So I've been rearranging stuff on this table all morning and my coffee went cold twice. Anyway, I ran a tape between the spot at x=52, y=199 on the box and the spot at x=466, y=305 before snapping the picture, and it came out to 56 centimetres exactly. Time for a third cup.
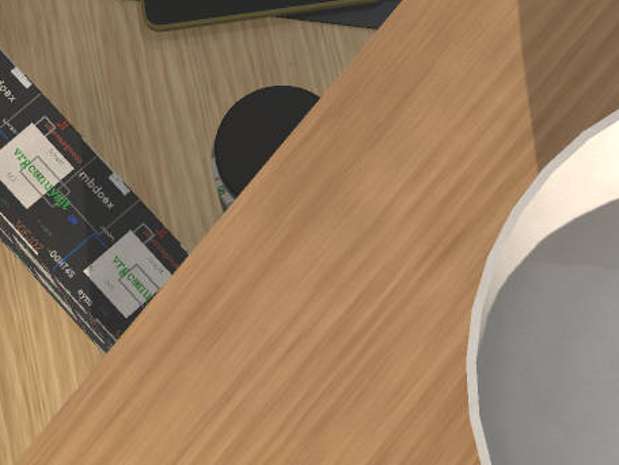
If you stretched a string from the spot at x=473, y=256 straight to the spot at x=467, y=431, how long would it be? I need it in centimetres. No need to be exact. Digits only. 6
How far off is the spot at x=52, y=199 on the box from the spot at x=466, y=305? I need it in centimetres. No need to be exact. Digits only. 56
